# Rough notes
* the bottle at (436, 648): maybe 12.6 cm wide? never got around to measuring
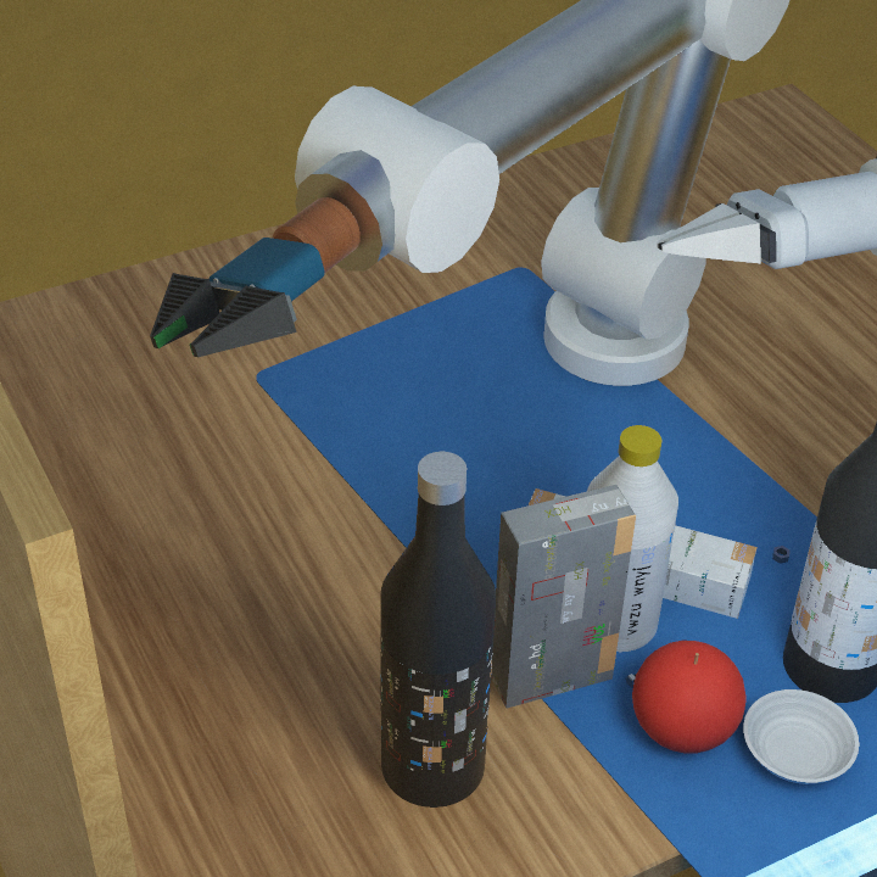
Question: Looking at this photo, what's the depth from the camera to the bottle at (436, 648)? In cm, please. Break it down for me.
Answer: Actual size ≈ 7.3 cm
Opposite edges: (381, 629), (493, 629)
Size in pixels = 493 − 381 = 112 px
Focal length ≈ 1660 px
Distance from the camera = focal length × actual size / size in pixels = 1660 × 7.3 / 112 = 108.2 cm
